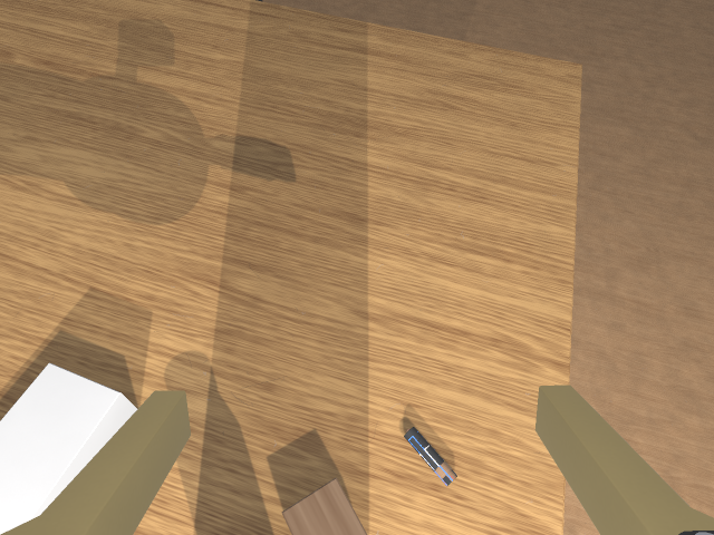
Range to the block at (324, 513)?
10.9 inches
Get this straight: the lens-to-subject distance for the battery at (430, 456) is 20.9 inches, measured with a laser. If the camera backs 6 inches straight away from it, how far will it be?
26.9 inches
